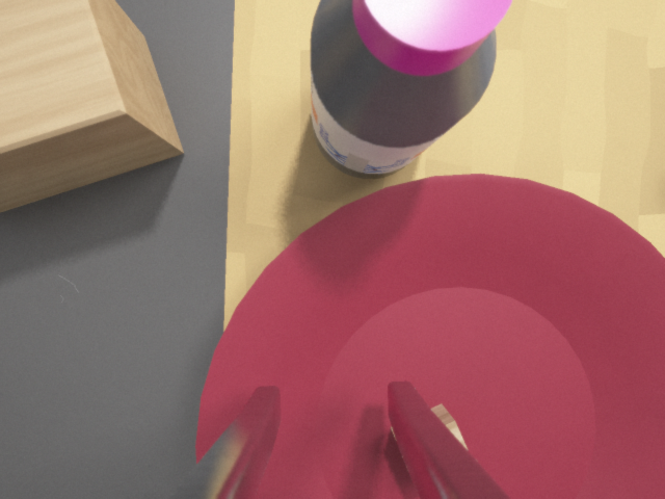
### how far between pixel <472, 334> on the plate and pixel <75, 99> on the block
163 millimeters

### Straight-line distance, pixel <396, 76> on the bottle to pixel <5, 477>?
216 millimeters

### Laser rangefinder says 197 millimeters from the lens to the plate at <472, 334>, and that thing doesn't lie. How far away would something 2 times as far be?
394 millimeters

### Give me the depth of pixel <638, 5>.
202 millimeters

